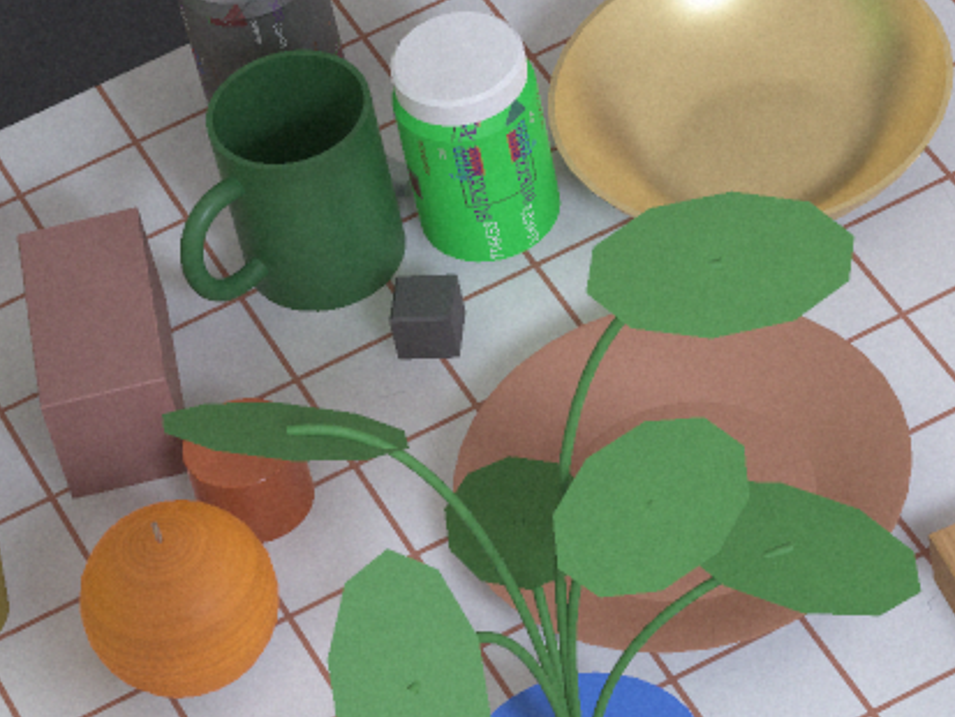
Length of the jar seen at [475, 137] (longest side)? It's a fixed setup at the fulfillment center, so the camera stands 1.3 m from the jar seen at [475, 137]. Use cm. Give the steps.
Distance = 130.0 cm (as stated)
Edges: (446, 14), (502, 257)
Span in pixels = sqrt((502 - 446)^2 + (257 - 14)^2) = 249 px
Focal length: about 4240 px
Actual span = distance * span in pixels / focal length = 130.0 * 249 / 4240 = 7.6 cm
